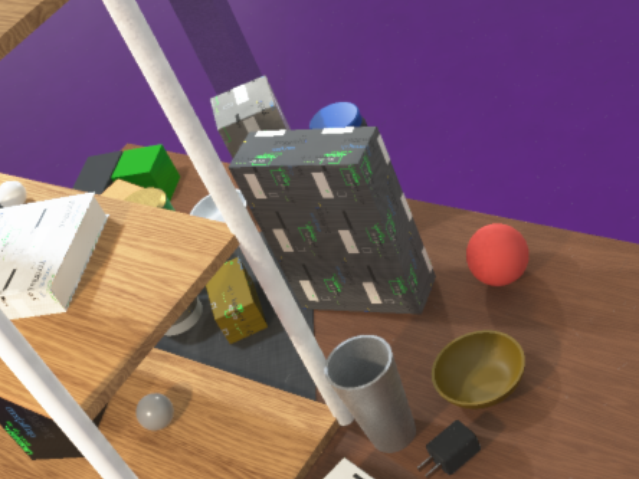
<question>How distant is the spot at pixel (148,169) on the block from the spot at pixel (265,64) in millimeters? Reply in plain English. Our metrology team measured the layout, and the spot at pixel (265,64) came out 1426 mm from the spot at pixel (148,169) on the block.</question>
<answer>No need to estimate: it's 1426 mm.</answer>
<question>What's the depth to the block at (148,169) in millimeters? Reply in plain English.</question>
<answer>Depth: 1138 mm.</answer>
